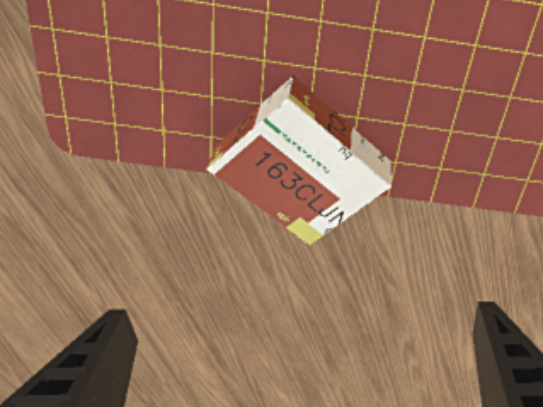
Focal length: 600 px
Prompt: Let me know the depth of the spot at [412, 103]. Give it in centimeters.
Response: Approx. 34 cm

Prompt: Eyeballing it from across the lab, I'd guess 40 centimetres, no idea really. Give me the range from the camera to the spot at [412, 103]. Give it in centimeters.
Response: Approx. 34 cm

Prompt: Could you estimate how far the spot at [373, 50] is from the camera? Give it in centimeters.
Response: Approx. 32.3 cm

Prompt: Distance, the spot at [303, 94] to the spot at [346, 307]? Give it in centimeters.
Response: Approx. 19.2 cm

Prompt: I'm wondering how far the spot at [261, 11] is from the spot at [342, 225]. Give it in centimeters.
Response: Approx. 15.8 cm

